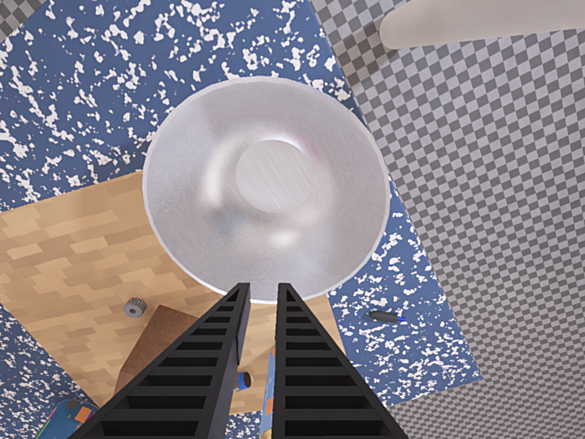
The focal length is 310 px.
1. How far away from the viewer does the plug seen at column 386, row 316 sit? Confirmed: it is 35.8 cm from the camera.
35.8 cm
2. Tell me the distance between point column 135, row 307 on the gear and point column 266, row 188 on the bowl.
~21.9 cm
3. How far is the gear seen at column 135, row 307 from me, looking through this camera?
~36.3 cm
